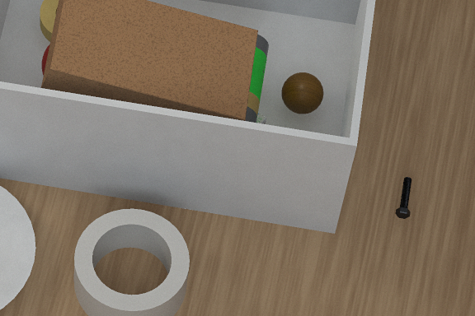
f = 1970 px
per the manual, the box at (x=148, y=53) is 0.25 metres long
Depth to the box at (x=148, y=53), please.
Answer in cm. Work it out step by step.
Actual size: about 25.0 cm (from the question)
Edge pixels: (51, 33), (252, 66)
Apparent size = sqrt((252 - 51)^2 + (66 - 33)^2) = 204 px
Depth = focal length * actual size / apparent size = 1970 * 25.0 / 204 = 241.4 cm
